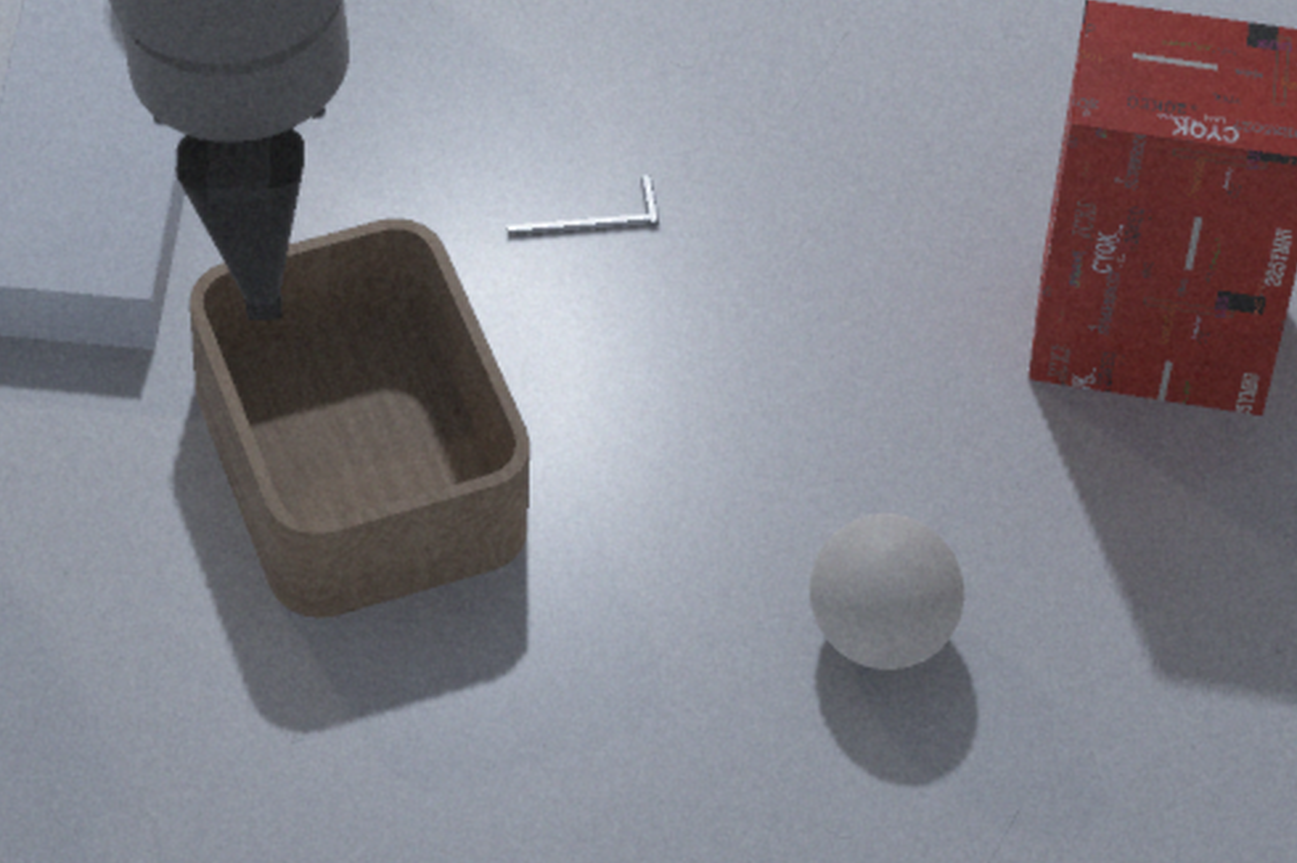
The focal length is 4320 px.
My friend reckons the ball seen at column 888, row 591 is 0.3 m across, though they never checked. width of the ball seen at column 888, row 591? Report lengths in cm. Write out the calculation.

Depth ≈ 157.3 cm
Opposite edges: (811, 591), (962, 591)
Apparent size = 962 - 811 = 151 px
Actual size = depth · apparent size / focal length = 157.3 · 151 / 4320 = 5.5 cm
